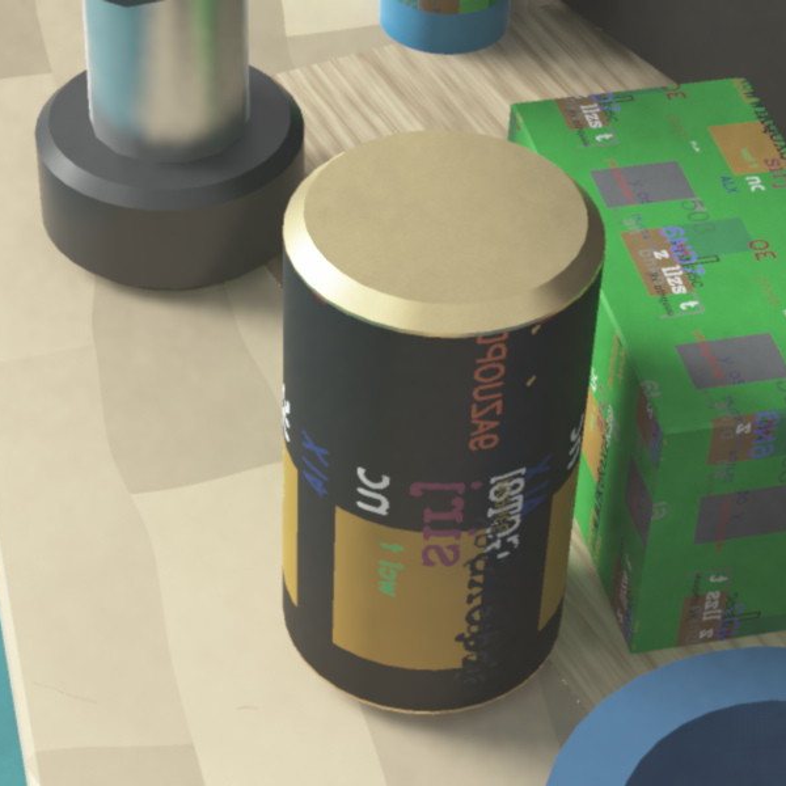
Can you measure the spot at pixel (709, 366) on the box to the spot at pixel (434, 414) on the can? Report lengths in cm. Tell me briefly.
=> Roughly 8 centimetres in a straight line.
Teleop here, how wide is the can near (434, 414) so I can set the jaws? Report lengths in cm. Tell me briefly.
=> Close to 6.4 centimetres.
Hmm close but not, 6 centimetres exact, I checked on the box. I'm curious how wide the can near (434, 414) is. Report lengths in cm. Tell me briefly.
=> 6 centimetres
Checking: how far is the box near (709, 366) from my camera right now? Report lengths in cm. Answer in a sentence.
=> It's 48.3 centimetres away.
